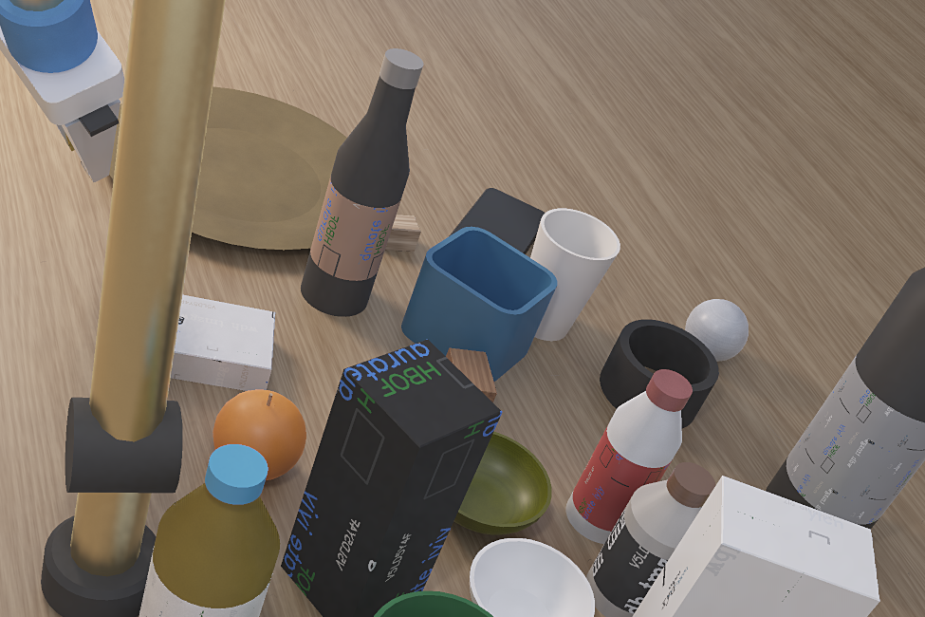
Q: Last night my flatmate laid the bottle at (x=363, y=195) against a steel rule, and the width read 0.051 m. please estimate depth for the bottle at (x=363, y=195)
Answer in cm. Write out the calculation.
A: True size = 5.1 cm (given)
Opposite edges: (332, 171), (402, 192)
Size in the image = √((402 - 332)² + (192 - 171)²) = 73 px
Focal length ≈ 1210 px
Depth = focal length × true size / size in the image = 1210 × 5.1 / 73 = 84.5 cm
